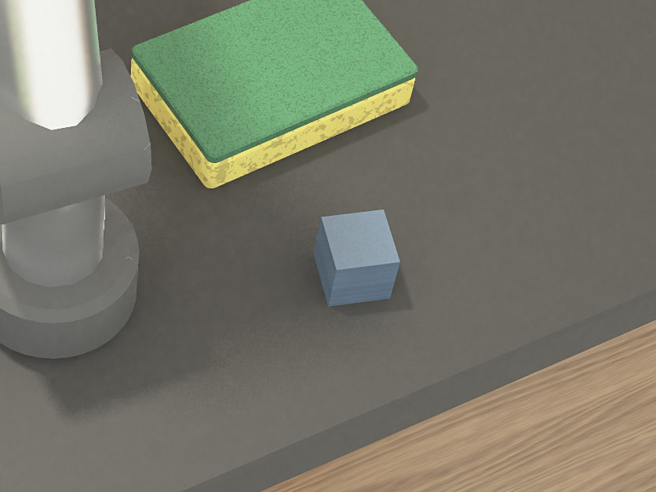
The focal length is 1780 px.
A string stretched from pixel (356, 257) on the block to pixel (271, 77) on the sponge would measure 10.5cm.
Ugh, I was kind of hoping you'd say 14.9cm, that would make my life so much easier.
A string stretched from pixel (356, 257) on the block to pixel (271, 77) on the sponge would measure 10.5cm.
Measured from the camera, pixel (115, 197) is 78.9cm away.
